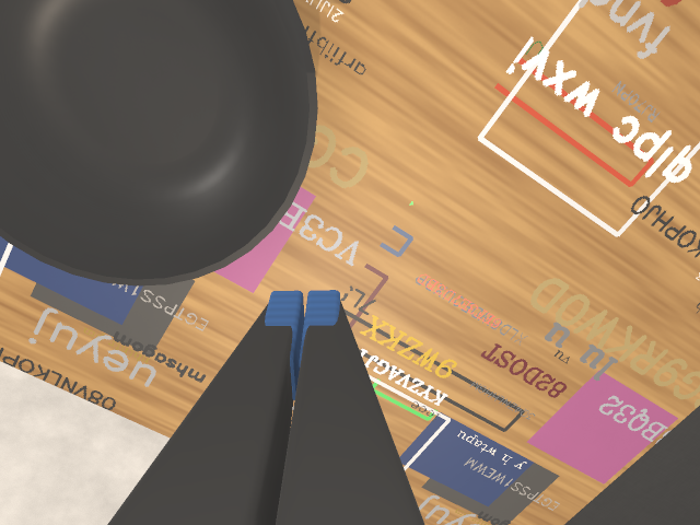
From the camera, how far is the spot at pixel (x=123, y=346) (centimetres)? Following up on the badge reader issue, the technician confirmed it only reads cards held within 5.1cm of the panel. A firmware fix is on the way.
27.1cm.
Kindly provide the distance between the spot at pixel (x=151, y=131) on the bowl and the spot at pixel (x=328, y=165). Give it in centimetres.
7.6cm.
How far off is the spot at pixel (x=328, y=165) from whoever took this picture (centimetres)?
23.4cm.
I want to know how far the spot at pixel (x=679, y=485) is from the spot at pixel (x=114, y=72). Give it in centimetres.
190.9cm.
